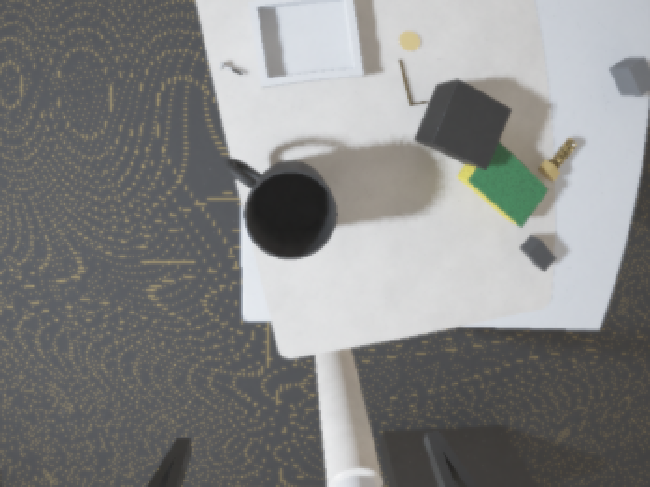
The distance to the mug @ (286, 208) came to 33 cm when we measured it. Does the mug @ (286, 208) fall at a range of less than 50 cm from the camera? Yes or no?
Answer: Yes.
